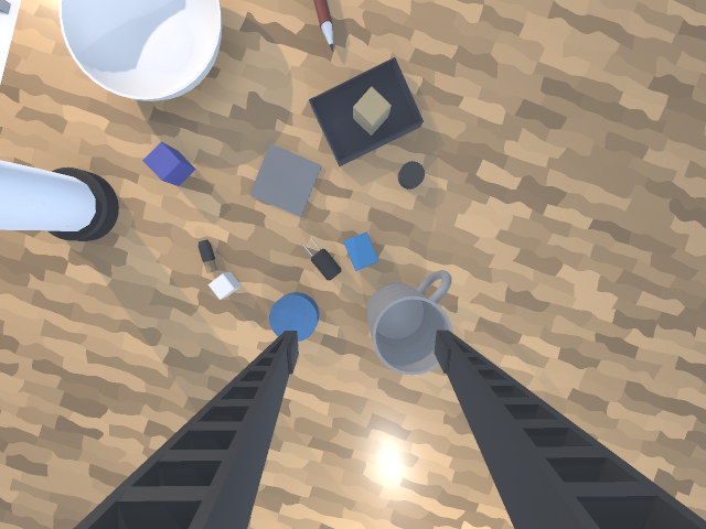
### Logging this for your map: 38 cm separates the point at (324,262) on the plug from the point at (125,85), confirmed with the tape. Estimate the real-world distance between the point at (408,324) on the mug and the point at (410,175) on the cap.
23 cm

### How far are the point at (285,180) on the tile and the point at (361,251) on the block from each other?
16.1 cm

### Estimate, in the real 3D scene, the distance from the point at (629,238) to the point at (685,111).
20.8 cm

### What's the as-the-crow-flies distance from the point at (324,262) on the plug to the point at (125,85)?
38 cm

